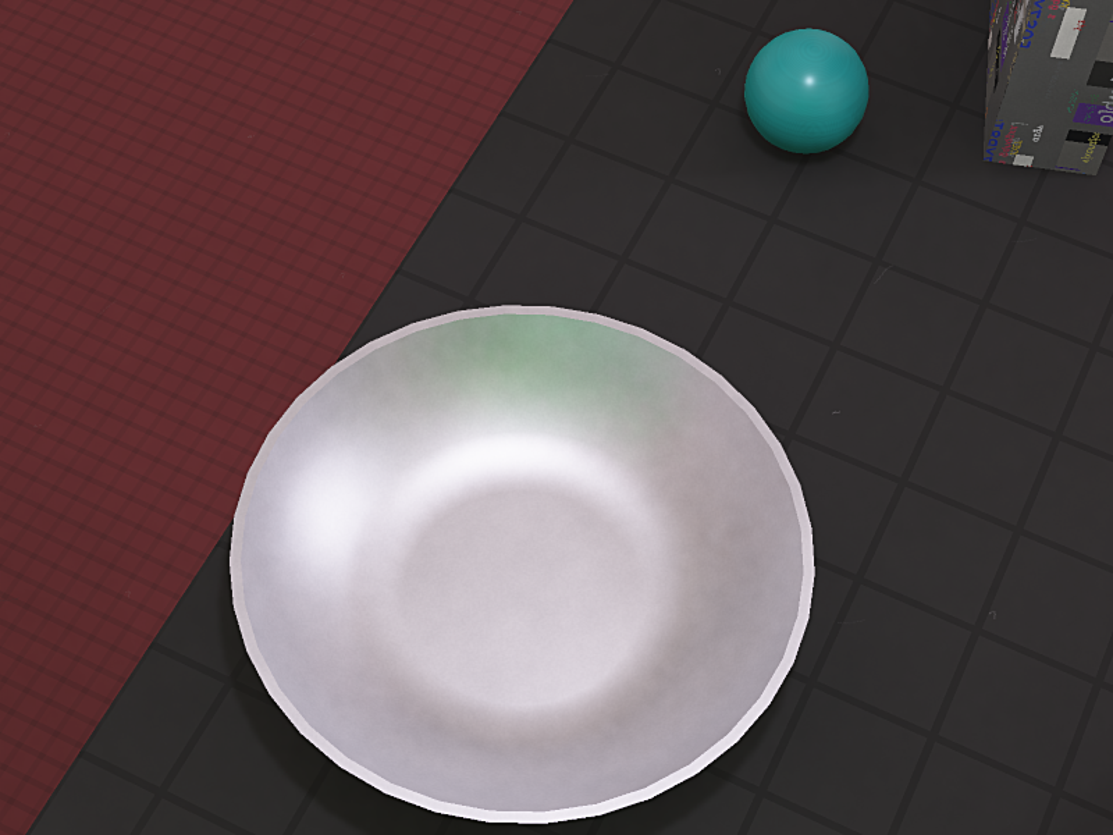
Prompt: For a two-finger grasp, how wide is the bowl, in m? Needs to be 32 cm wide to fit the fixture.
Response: Approx. 0.157 m

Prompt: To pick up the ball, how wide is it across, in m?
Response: Approx. 0.039 m

